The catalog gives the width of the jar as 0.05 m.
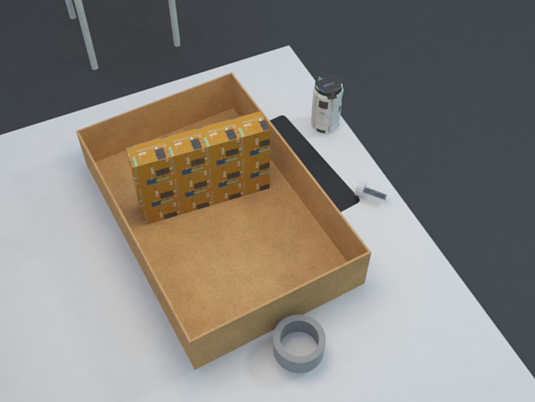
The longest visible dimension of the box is 0.22 m.
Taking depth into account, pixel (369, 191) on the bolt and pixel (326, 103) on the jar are 0.17 m apart.
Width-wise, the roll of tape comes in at 0.07 m.
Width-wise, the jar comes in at 0.05 m.
